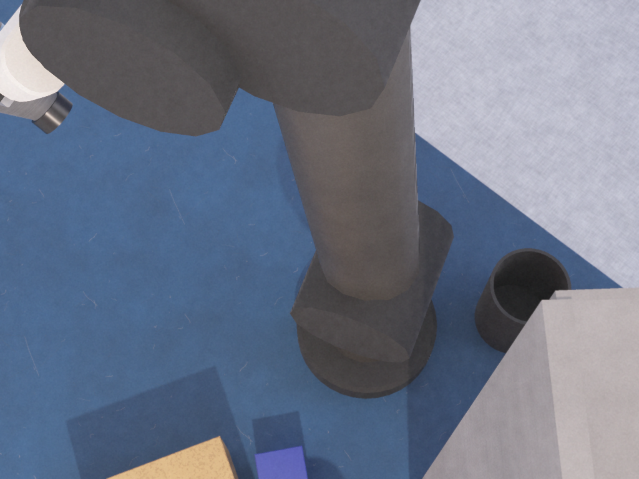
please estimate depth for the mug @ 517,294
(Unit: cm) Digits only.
102.1
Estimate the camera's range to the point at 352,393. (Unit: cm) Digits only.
97.3
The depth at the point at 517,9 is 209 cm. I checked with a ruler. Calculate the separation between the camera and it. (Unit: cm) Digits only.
209
